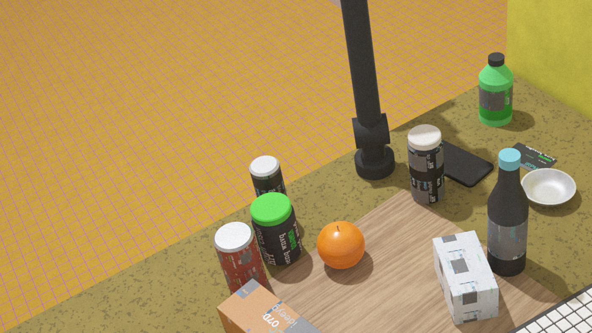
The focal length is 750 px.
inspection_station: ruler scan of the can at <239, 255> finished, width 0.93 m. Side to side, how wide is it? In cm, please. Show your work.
0.93 m can't be right, so I'll go by the picture.
Depth ~ 118.8 cm
Opposite edges: (220, 263), (259, 251)
Apparent size = sqrt((259 - 220)**2 + (263 - 251)**2) = 41 px
Real size = depth * apparent size / focal length = 118.8 * 41 / 750 = 6.5 cm
